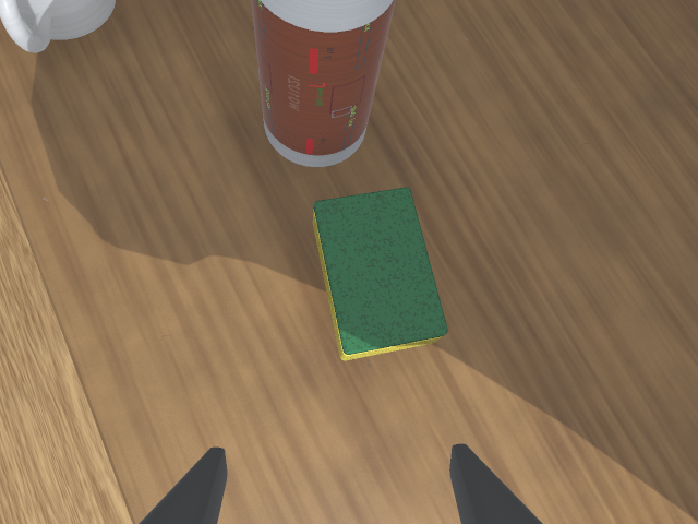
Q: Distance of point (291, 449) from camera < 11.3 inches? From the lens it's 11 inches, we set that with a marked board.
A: Yes.
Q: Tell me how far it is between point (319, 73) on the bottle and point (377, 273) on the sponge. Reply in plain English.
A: Measured in 3D, the distance from point (319, 73) on the bottle to point (377, 273) on the sponge is 4.1 inches.
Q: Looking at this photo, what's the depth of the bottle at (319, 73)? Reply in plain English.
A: The distance from the camera to the bottle at (319, 73) is 9.7 inches.
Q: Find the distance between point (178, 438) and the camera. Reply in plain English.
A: The distance from the camera to point (178, 438) is 10.9 inches.
